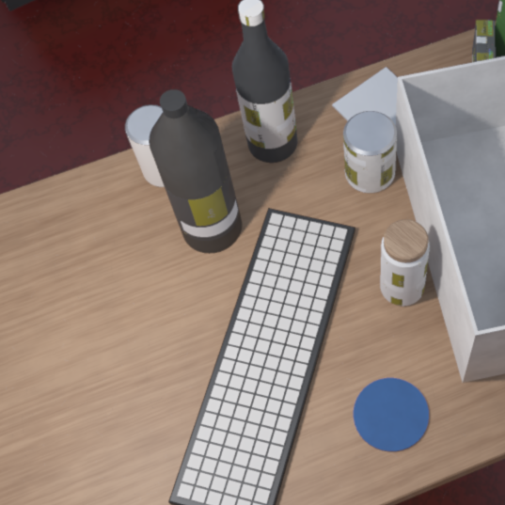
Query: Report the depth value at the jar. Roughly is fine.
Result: 119 centimeters.
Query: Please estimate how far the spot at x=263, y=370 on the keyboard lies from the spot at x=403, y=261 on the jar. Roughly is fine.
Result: 24 centimeters.
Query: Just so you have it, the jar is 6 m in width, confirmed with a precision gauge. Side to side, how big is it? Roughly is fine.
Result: It looks closer to 6 centimeters, so I'd double-check that 6 m.
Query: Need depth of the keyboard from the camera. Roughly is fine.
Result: 126 centimeters.
